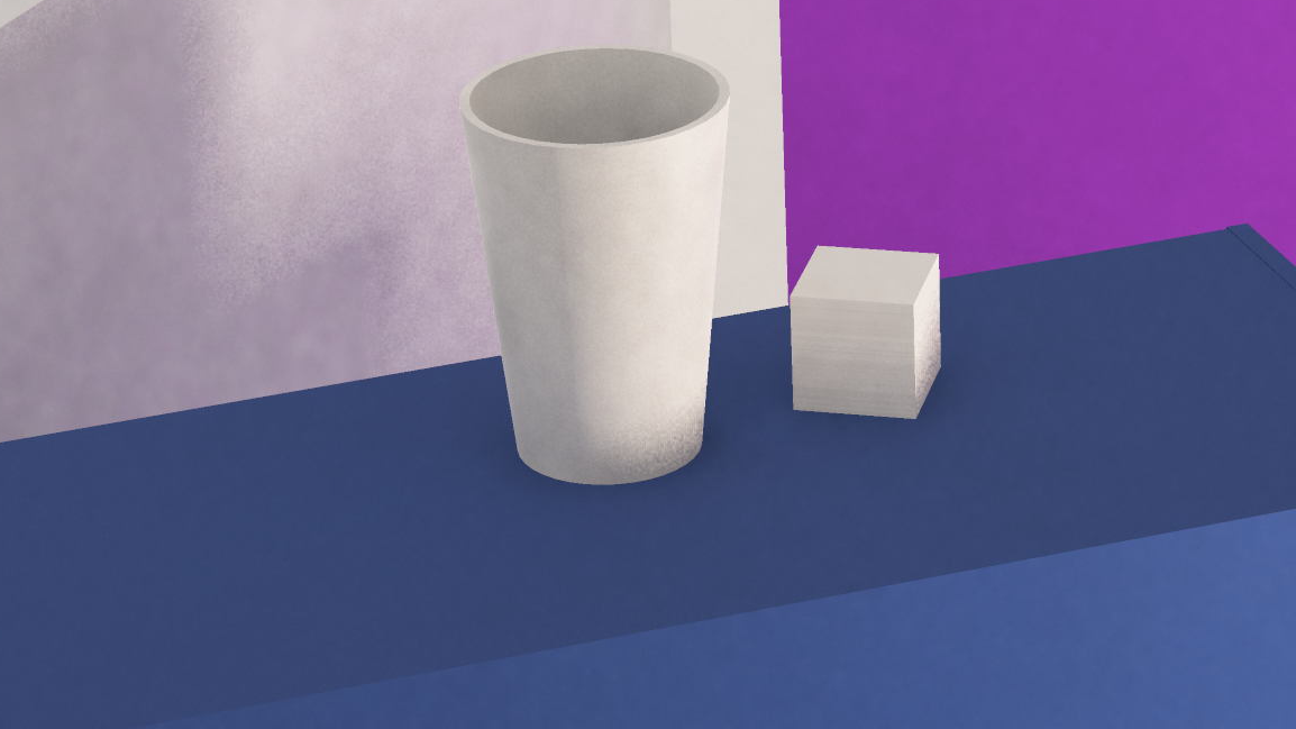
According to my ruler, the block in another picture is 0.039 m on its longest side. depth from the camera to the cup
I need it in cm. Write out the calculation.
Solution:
Actual size ≈ 13.0 cm
Edge pixels: (594, 45), (594, 483)
Size in the image = 483 − 45 = 438 px
Focal length ≈ 5690 px
Distance from the camera = focal length × actual size / size in the image = 5690 × 13.0 / 438 = 168.9 cm
